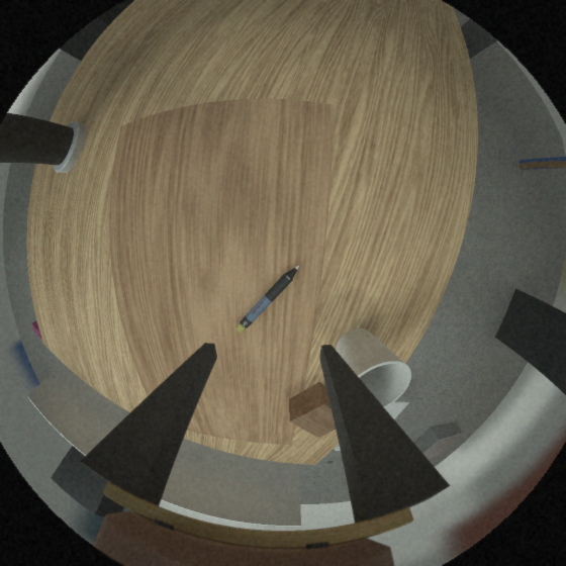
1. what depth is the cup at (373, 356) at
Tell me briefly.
About 159 millimetres.
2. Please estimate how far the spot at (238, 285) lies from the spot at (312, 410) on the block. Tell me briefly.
approx 175 millimetres
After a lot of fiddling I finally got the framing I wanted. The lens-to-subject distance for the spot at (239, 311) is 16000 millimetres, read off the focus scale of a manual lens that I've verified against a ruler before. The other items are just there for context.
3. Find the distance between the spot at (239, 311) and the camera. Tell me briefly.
Roughly 217 millimetres. The 16000 millimetres figure must have the wrong number or unit.
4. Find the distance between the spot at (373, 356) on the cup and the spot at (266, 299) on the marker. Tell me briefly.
Roughly 117 millimetres in a straight line.
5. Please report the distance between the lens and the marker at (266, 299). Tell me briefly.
It's 202 millimetres away.
